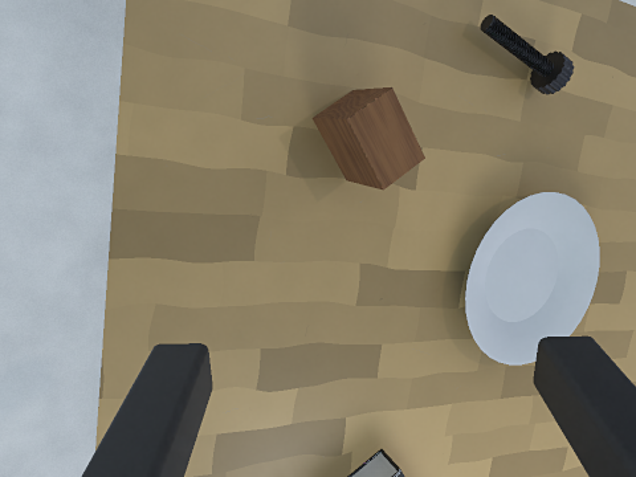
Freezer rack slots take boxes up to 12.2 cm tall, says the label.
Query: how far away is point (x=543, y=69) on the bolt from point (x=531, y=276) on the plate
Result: I get 16.3 cm.
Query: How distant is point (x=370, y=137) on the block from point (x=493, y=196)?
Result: Approximately 15.3 cm.
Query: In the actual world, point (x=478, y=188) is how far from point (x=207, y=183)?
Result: It's about 20.4 cm.
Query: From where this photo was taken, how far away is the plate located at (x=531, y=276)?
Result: I'd say 43.1 cm.
